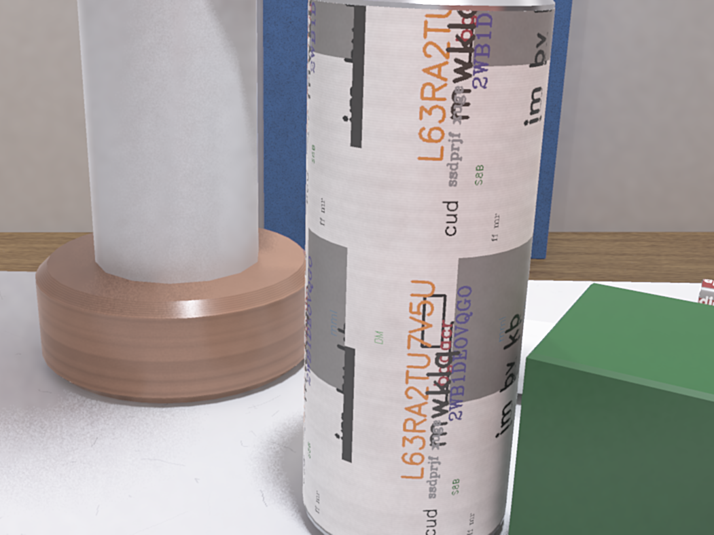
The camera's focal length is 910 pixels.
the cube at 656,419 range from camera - 191 mm.
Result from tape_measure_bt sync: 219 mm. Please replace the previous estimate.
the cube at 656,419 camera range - 219 mm.
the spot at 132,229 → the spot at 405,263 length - 151 mm.
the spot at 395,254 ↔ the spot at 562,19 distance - 2491 mm.
